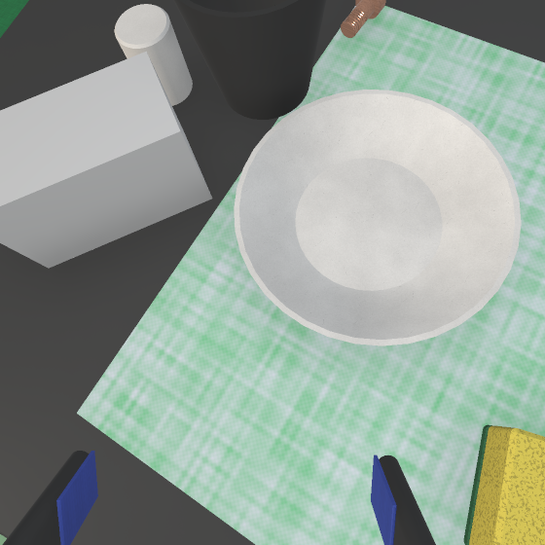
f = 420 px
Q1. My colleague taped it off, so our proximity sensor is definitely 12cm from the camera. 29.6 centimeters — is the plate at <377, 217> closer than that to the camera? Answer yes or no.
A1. Yes.

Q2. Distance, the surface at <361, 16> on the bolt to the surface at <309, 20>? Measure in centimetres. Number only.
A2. 9.4

